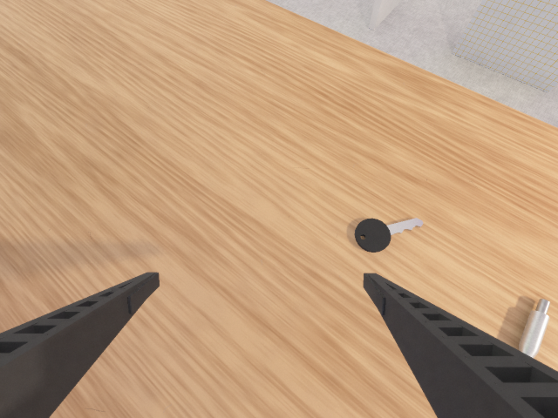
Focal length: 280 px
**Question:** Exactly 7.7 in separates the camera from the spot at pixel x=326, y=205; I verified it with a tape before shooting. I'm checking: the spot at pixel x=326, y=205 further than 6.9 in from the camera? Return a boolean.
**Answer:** true

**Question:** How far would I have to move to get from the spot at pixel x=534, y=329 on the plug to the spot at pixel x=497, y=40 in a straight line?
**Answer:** 57.7 in

